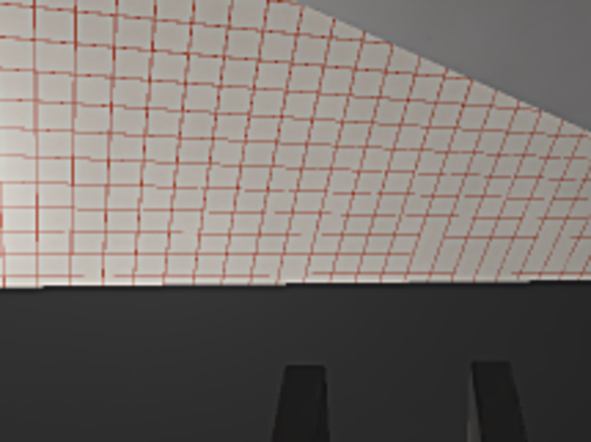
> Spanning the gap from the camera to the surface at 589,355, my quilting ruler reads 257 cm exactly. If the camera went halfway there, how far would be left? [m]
That comes to 1.285 m.
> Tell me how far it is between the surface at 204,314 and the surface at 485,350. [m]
I get 0.926 m.
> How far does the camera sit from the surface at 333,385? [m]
2.45 m from the camera.
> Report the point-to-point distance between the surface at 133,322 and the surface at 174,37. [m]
It comes to 1.735 m.
